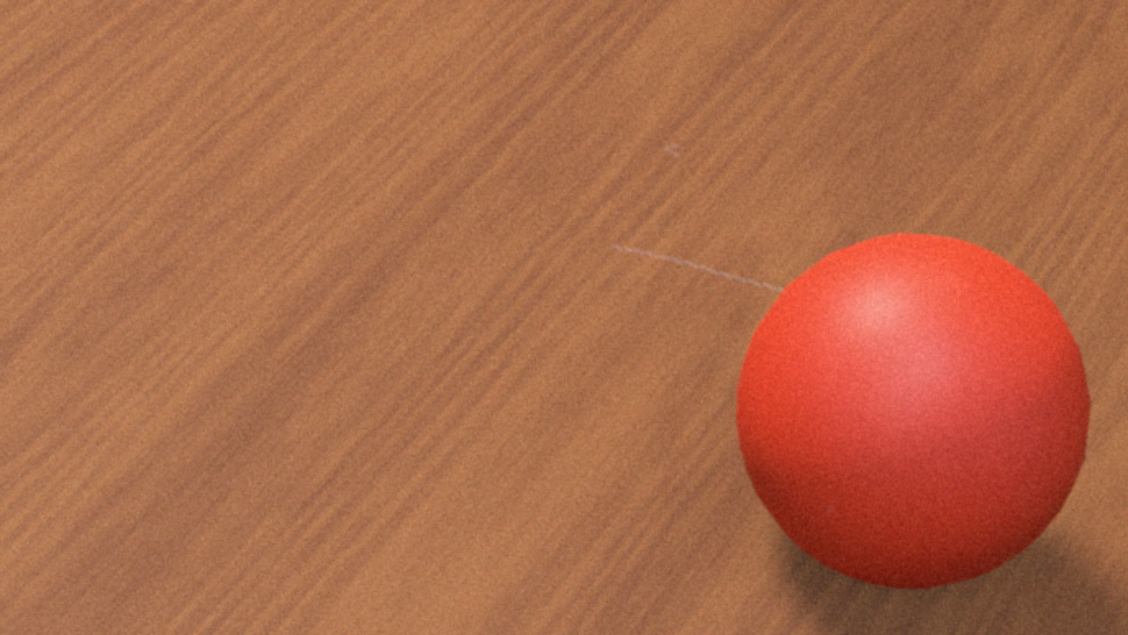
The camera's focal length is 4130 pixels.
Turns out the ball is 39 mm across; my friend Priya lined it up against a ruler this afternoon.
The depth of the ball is 444 mm.
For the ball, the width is 39 mm.
